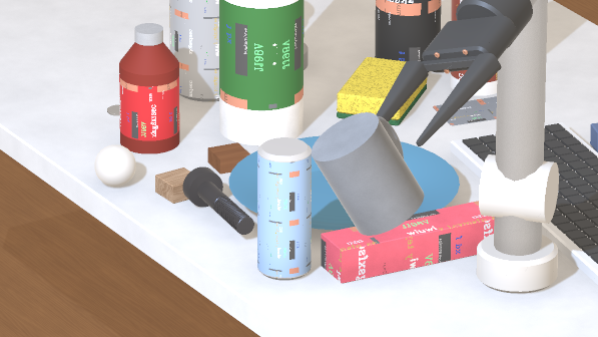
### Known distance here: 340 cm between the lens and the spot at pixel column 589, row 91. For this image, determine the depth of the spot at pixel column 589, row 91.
The depth of the spot at pixel column 589, row 91 is 340 cm.

